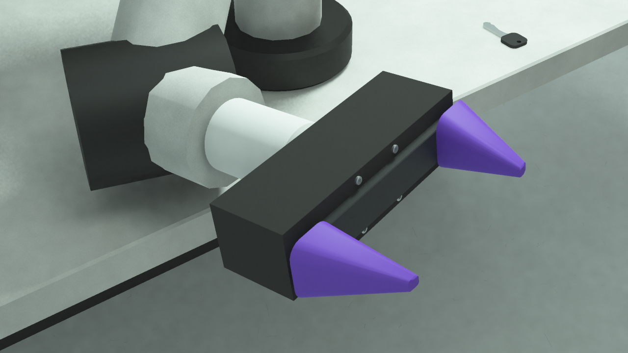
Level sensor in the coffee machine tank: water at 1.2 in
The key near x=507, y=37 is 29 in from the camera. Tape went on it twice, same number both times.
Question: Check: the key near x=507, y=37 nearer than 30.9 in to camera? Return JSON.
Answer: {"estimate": true}

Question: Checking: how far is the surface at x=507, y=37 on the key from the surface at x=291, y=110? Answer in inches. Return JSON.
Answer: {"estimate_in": 7.7}

